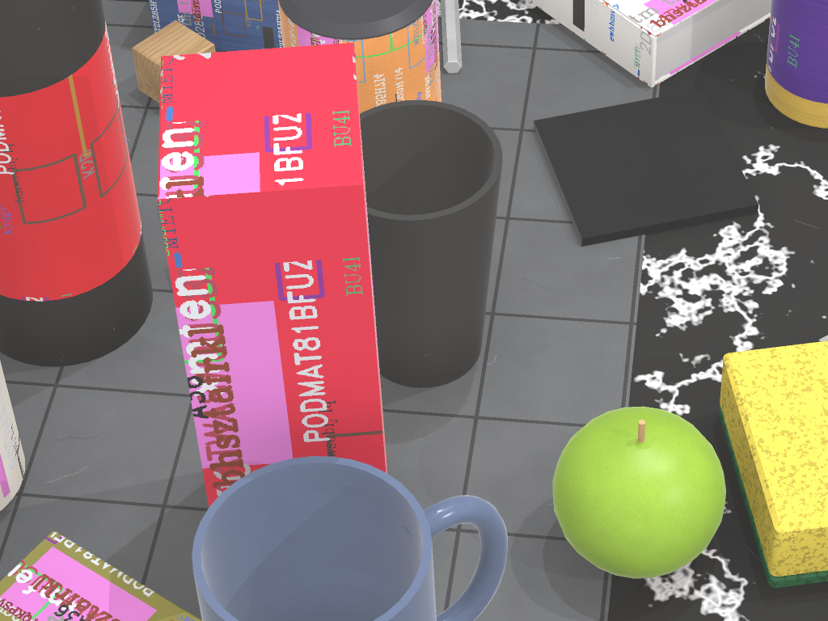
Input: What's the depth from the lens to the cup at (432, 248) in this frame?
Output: Roughly 35.1 inches
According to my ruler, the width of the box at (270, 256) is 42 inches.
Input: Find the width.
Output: About 2.6 inches, going by the photo. Is 42 inches a typo?
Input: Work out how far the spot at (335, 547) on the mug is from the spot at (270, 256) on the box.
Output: Roughly 5.1 inches
